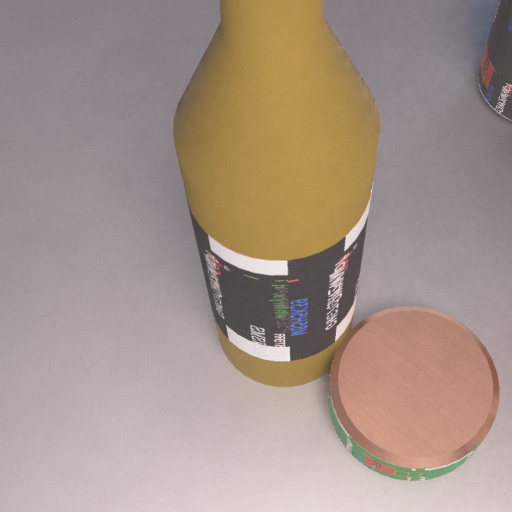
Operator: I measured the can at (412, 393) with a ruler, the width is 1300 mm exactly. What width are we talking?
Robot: I think there's been a mix-up: it looks like 84 mm, not 1300 mm.
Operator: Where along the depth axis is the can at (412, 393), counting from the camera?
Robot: It's roughly 412 mm from the lens.
